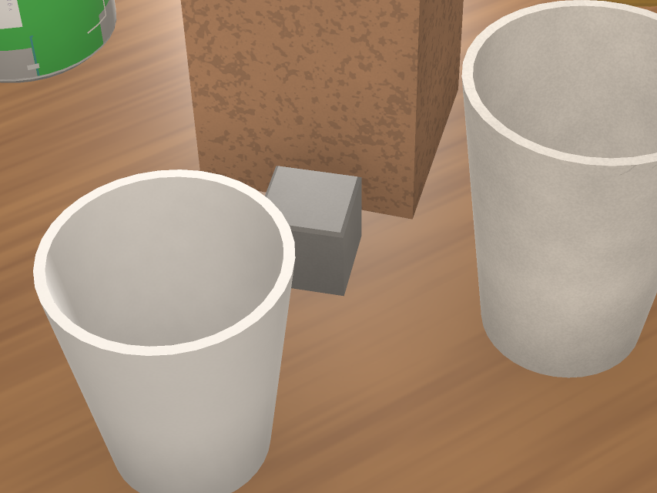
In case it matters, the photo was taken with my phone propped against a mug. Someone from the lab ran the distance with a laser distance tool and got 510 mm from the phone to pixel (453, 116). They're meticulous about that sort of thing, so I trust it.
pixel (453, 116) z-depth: 510 mm.
